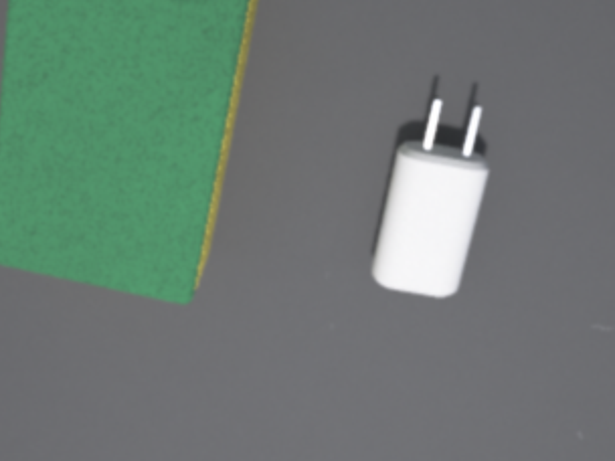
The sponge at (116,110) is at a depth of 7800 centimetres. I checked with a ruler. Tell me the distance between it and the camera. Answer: 7800 centimetres can't be right. It looks like about 27 centimetres.
